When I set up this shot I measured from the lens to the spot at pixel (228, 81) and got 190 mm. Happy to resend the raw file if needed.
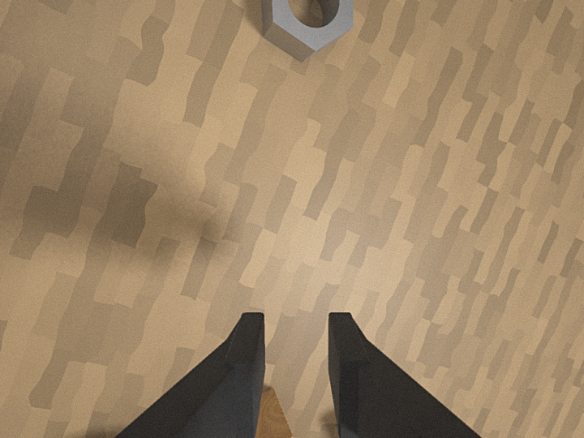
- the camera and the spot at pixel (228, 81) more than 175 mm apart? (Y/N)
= Y
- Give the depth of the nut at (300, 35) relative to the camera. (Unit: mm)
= 175
